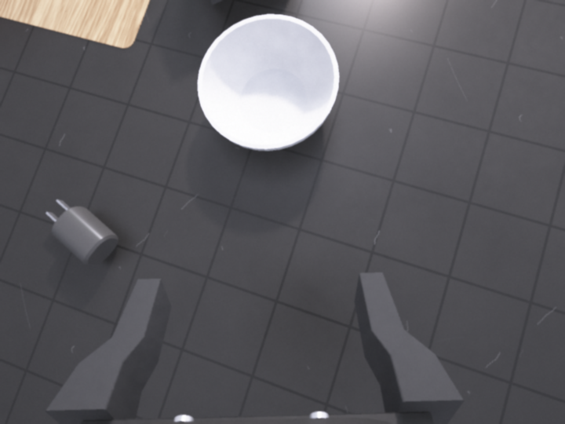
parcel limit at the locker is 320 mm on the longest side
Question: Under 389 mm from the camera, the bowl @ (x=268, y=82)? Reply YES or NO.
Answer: YES

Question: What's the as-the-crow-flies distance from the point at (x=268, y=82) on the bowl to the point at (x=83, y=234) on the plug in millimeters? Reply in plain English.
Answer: About 189 mm apart.

